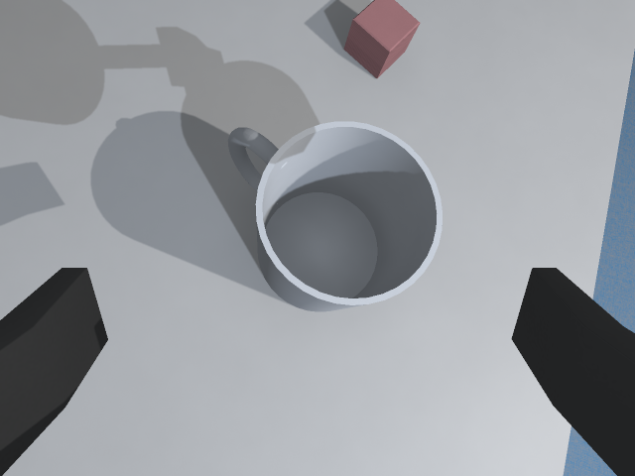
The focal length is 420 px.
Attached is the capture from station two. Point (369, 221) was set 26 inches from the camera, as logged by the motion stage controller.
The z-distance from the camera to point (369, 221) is 26 inches.
